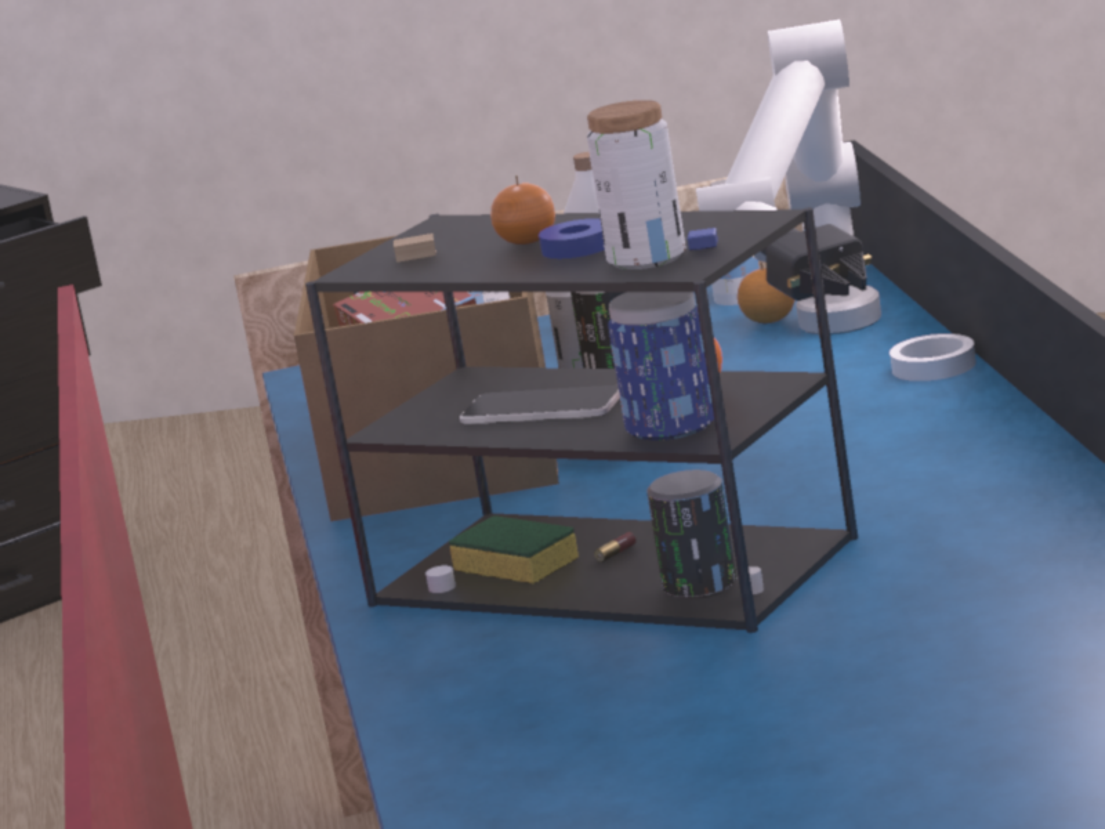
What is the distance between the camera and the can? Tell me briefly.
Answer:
Close to 2.81 m.
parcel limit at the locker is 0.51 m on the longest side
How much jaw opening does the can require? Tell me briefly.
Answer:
About 0.07 m across.
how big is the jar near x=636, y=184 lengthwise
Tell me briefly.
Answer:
It measures roughly 0.15 m.
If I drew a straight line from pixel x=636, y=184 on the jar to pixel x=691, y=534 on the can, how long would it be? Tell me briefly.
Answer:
That's roughly 0.35 m.
